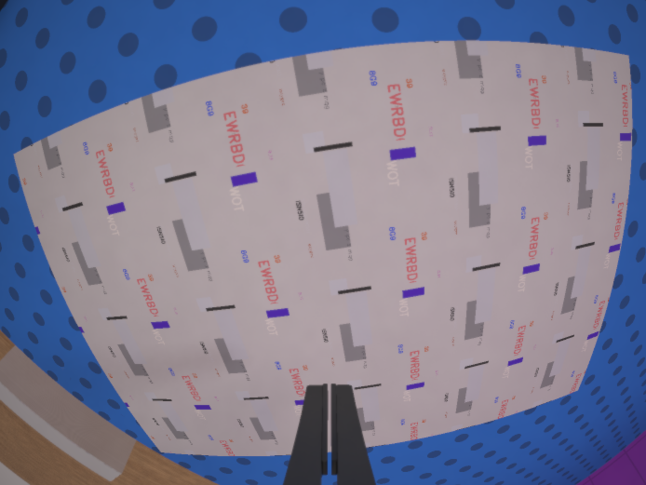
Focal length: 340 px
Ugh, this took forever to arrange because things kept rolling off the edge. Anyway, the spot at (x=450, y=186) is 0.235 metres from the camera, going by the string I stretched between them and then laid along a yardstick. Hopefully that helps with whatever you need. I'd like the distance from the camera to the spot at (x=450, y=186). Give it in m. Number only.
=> 0.235
